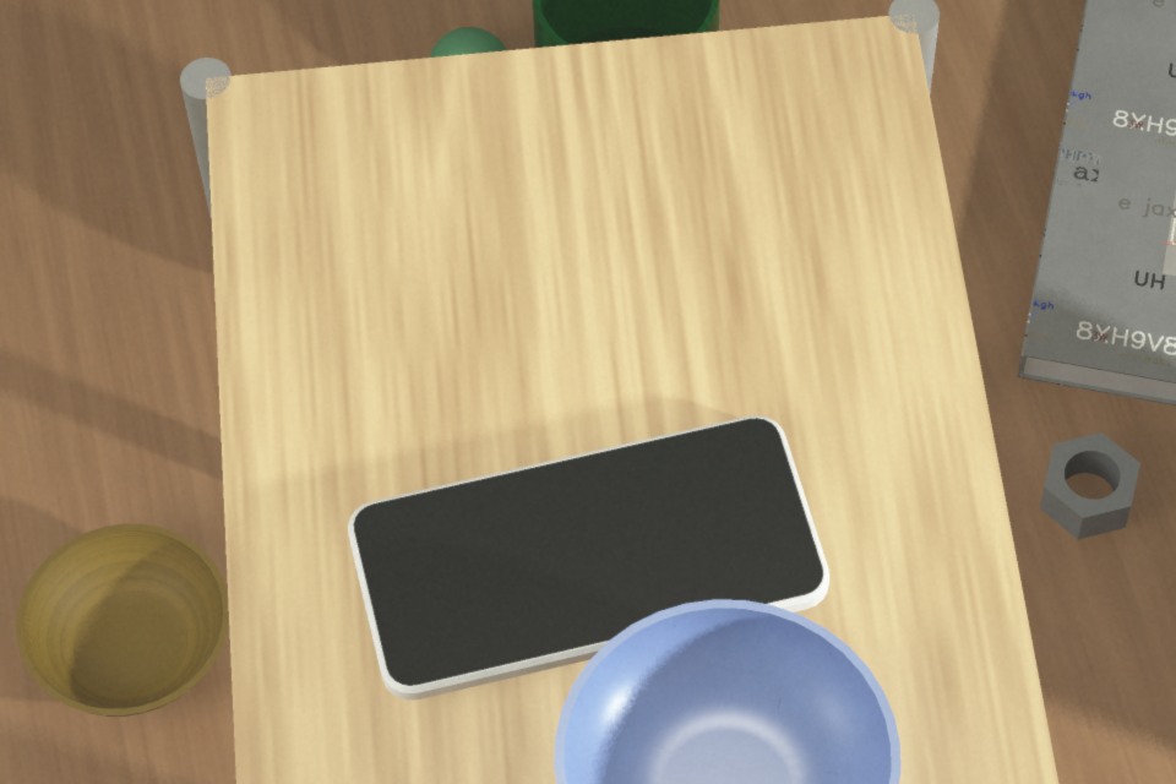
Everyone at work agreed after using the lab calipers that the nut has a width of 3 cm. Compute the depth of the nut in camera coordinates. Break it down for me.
Physical span ≈ 3.0 cm (given)
Edges: (1046, 476), (1132, 495)
Apparent span = √((1132 - 1046)² + (495 - 476)²) = 88 px
Focal length ≈ 3150 px
Distance = focal length · physical span / apparent span = 3150 · 3.0 / 88 = 107.4 cm
